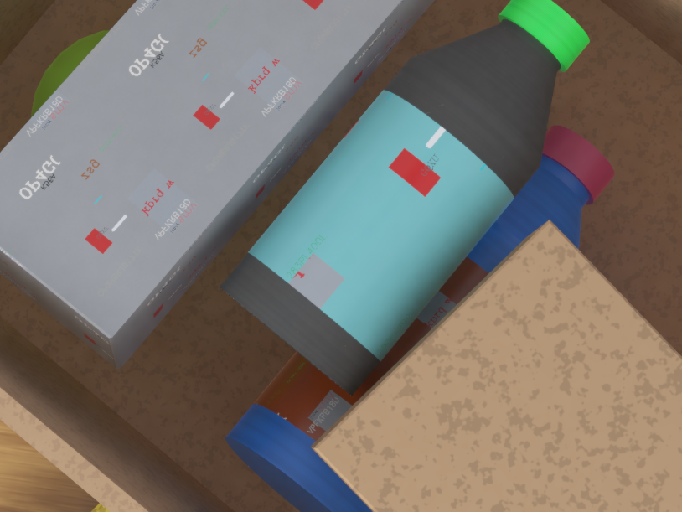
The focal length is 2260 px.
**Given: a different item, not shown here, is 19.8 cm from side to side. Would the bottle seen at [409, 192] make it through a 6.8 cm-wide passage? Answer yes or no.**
Yes.

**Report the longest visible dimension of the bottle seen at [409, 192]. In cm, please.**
Approx. 14.5 cm.

